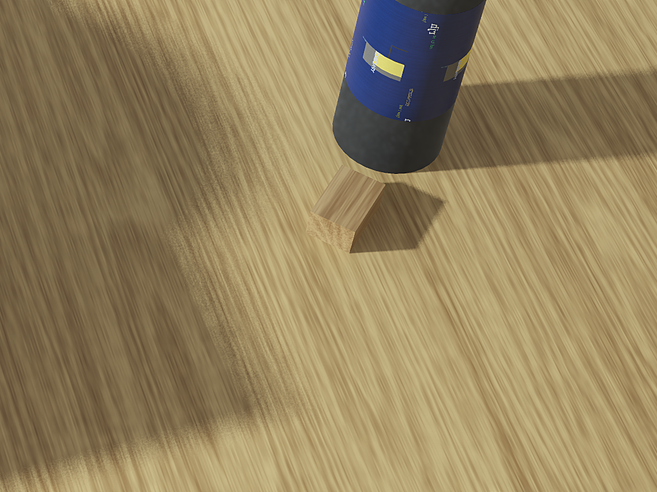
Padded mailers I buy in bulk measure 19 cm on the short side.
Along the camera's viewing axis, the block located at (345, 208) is 104 cm out.
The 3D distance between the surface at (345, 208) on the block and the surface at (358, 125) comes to 5 cm.
